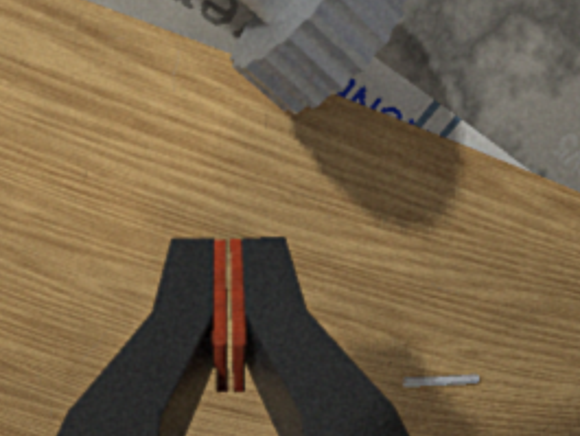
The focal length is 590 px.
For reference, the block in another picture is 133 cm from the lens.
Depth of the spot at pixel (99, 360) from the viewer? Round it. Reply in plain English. I'd say 20 cm.
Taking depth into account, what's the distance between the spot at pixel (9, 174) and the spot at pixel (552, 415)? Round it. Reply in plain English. It comes to 25 cm.
